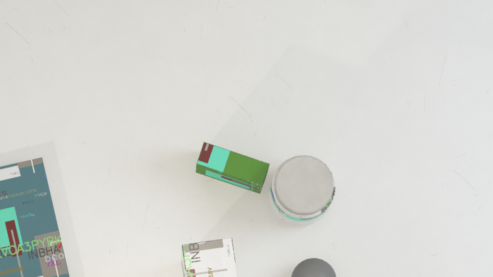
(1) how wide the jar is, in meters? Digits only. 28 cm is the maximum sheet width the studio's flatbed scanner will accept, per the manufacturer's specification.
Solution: 0.08
